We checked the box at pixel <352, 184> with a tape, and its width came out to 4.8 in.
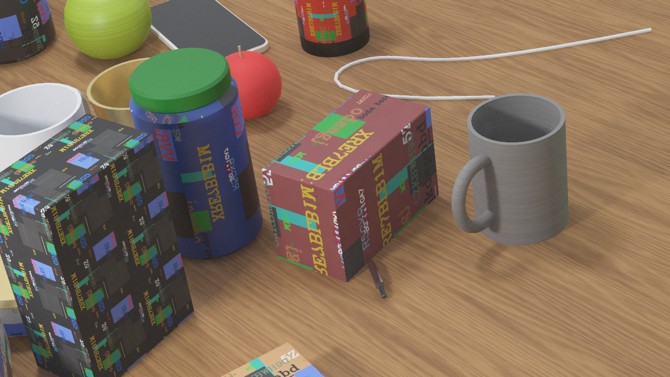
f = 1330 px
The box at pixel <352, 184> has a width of 4.8 in.
